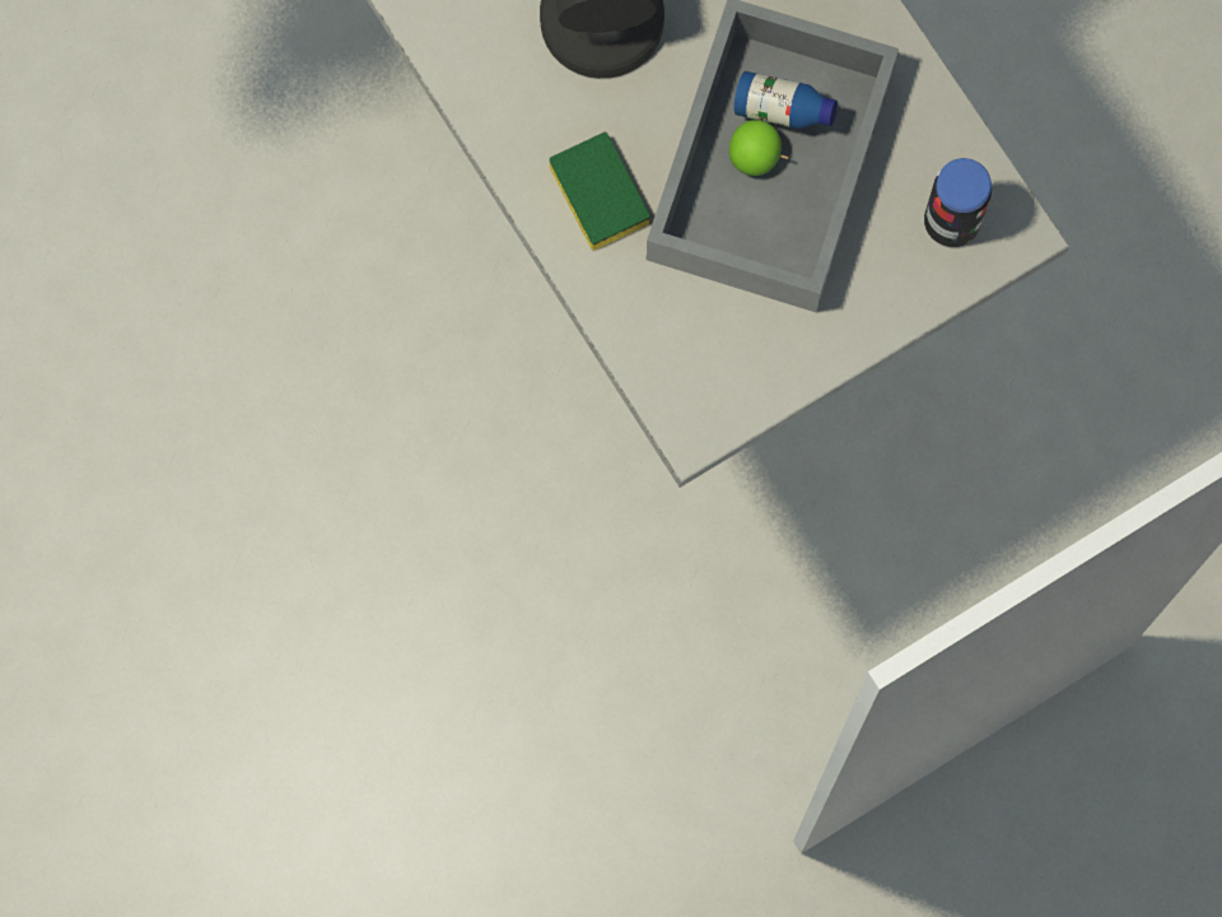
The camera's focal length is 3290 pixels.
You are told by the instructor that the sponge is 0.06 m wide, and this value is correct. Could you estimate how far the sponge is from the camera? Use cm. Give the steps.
Real size ≈ 6.0 cm (as stated)
Opposite edges: (569, 206), (629, 175)
Size in pixels = √((629 - 569)² + (206 - 175)²) = 68 px
Distance from the camera = focal length × real size / size in pixels = 3290 × 6.0 / 68 = 290.3 cm
